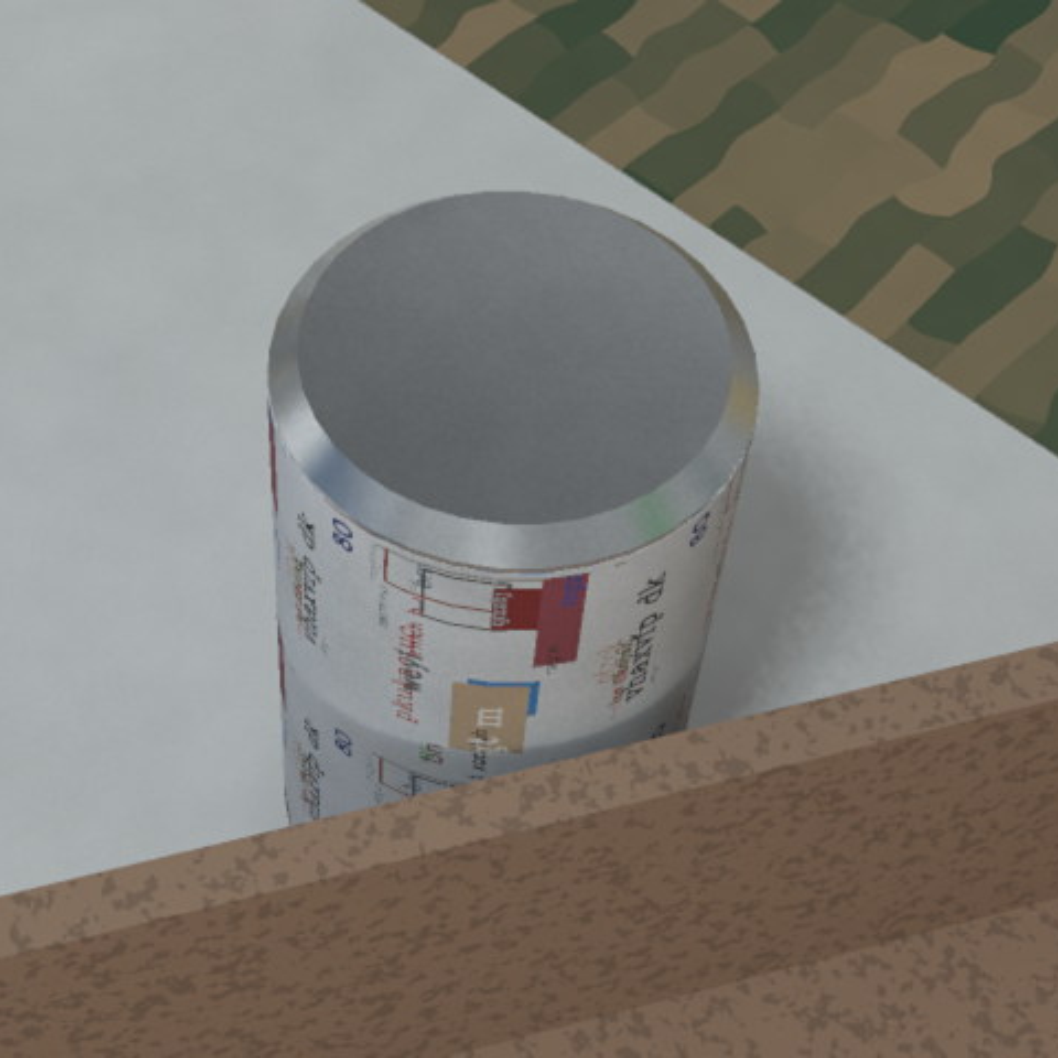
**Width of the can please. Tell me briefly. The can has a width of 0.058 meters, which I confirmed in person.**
0.058 meters wide.

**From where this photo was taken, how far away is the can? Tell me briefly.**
0.274 meters.

